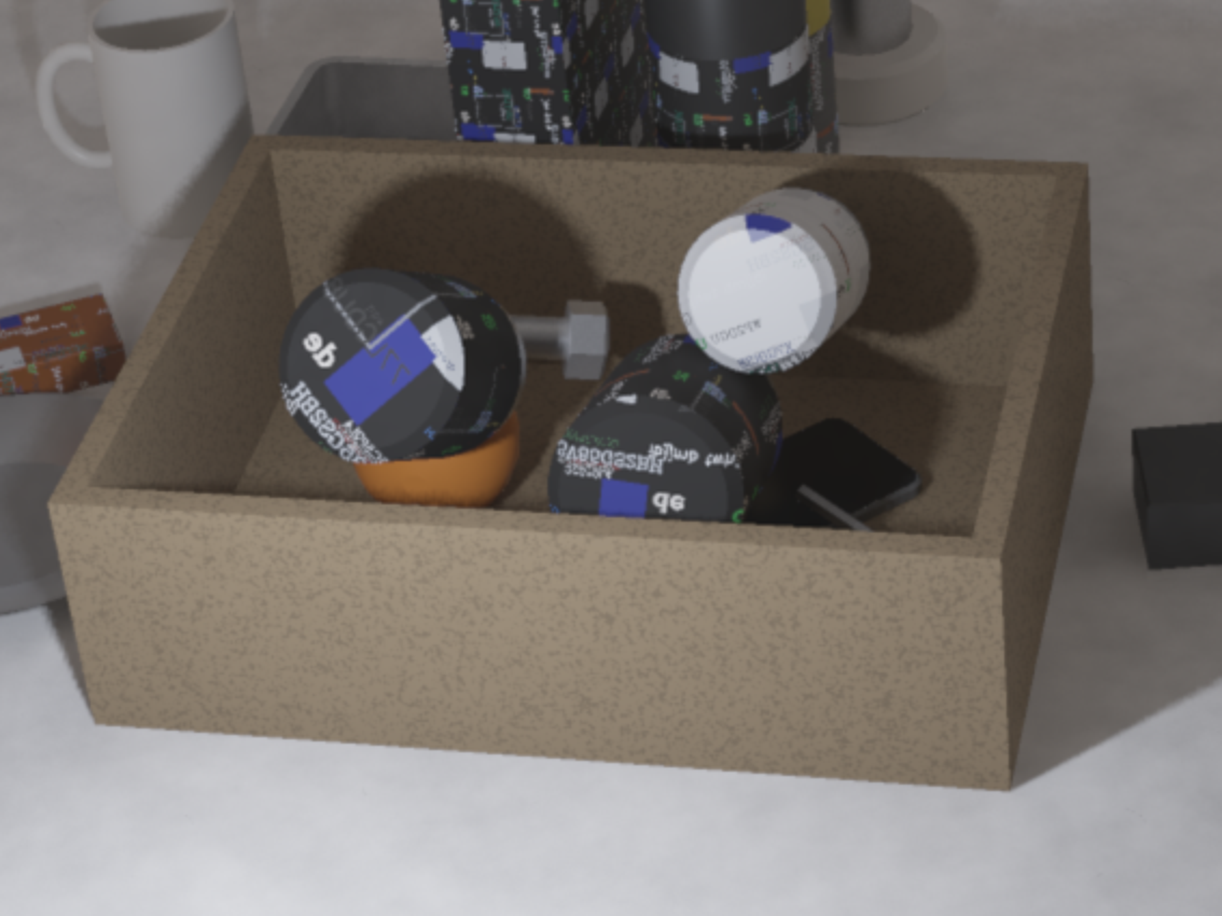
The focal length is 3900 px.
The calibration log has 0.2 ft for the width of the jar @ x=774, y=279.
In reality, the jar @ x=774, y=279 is 0.2 ft wide.
